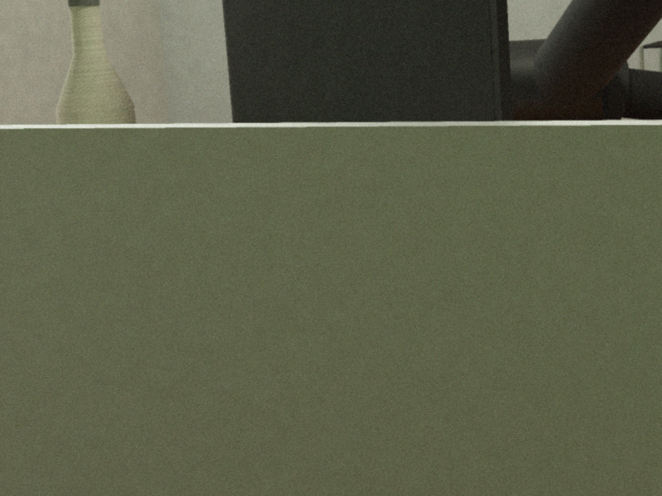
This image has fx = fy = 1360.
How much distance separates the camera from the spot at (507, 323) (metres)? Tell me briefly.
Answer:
0.794m, roughly.
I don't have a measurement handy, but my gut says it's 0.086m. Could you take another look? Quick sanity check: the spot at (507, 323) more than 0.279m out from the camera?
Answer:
yes
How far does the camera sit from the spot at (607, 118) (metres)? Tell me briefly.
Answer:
The camera is 1.538m from the spot at (607, 118).
